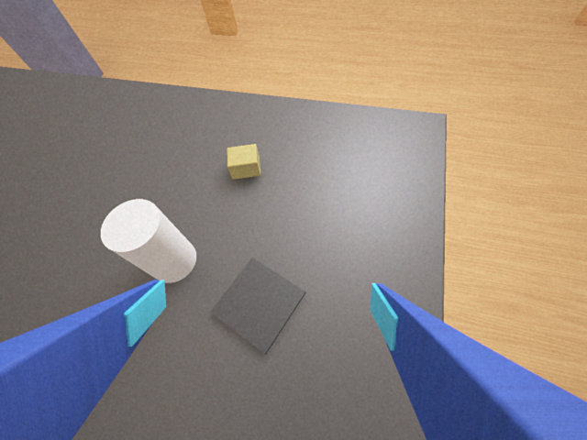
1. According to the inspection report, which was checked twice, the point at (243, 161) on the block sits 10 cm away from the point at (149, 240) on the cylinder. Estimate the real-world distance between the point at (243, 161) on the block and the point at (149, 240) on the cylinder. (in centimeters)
10 centimetres
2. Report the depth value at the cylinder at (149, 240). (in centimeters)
about 16 centimetres
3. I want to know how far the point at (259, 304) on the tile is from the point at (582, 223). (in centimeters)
about 120.5 centimetres
